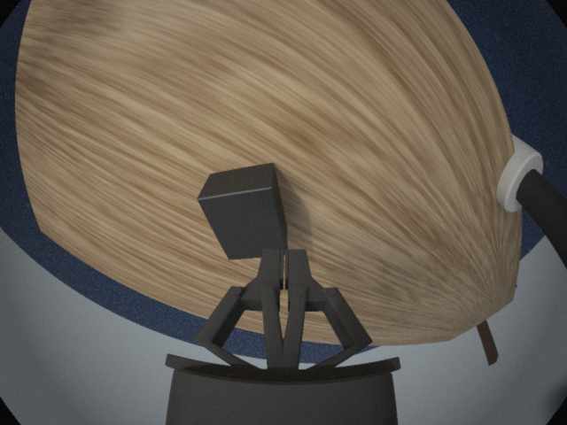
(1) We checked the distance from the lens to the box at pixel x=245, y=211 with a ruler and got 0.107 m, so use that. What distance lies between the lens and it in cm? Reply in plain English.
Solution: The depth of the box at pixel x=245, y=211 is 10.7 centimeters.
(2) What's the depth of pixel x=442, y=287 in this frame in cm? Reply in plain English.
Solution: The distance between the lens and pixel x=442, y=287 is 24 centimeters.
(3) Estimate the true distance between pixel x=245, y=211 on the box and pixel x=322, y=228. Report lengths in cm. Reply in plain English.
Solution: Taking depth into account, pixel x=245, y=211 on the box and pixel x=322, y=228 are 6.8 centimeters apart.
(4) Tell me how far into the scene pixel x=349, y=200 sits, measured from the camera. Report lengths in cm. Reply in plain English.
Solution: The scene depth at pixel x=349, y=200 is 13.7 centimeters.
